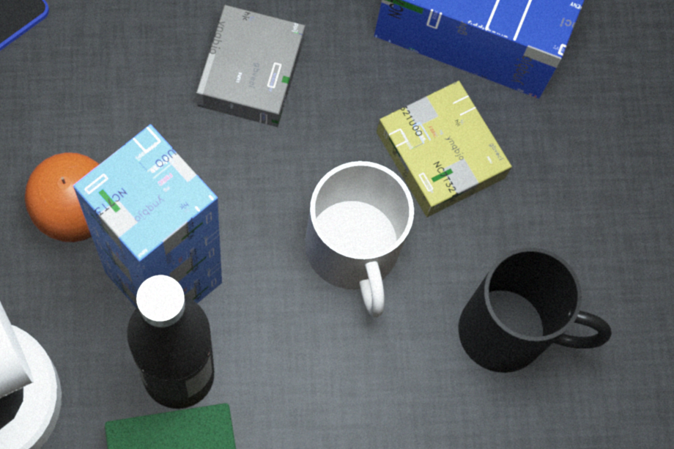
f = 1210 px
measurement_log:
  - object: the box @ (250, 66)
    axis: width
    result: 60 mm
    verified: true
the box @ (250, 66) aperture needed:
60 mm
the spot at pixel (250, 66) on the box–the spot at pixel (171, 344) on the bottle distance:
257 mm
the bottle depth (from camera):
666 mm
